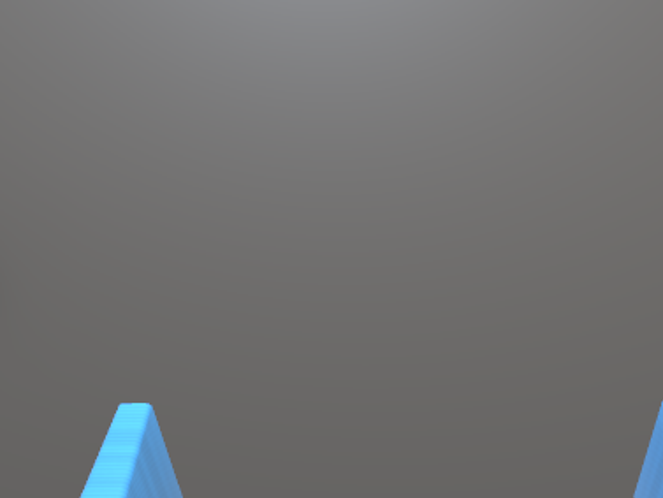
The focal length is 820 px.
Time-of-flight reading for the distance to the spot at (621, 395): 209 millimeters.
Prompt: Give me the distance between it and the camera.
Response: 209 millimeters

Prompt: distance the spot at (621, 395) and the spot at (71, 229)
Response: 145 millimeters

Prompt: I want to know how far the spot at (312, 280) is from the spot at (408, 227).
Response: 28 millimeters

